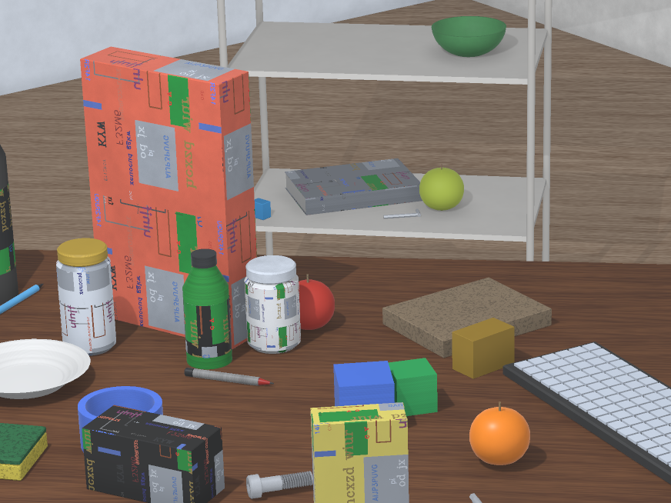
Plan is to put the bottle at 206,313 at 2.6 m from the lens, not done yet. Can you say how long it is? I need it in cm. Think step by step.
Distance from the camera ≈ 275.9 cm
Opposite edges: (203, 248), (209, 368)
Size in pixels = sqrt((209 - 203)^2 + (368 - 248)^2) = 120 px
Focal length ≈ 2350 px
Real size = distance from the camera * size in pixels / focal length = 275.9 * 120 / 2350 = 14.1 cm
